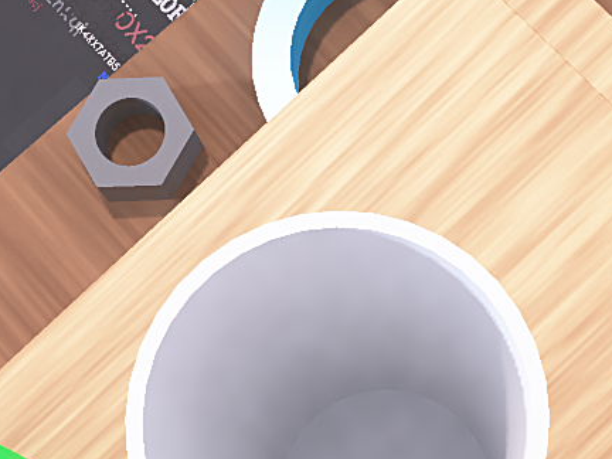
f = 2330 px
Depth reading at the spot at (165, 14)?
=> Roughly 184 cm
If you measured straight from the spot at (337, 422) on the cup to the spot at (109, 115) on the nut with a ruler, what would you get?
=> Roughly 31 cm
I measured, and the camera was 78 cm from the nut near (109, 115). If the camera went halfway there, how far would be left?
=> 39 cm
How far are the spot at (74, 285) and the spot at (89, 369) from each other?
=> Roughly 26.9 cm
